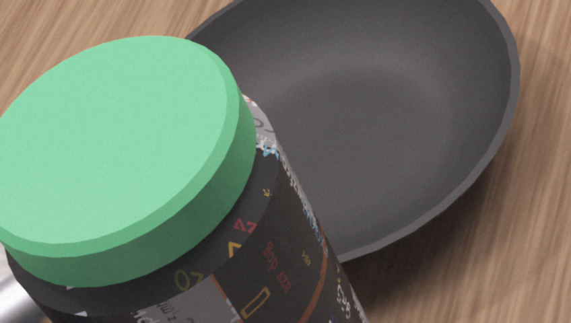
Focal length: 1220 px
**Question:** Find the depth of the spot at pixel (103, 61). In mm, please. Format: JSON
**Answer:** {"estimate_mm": 277}

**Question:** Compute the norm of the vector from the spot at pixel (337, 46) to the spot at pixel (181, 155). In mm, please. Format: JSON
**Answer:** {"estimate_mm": 213}

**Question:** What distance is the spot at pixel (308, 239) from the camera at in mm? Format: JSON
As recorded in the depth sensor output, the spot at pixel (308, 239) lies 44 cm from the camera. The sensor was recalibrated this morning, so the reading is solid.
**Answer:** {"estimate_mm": 440}

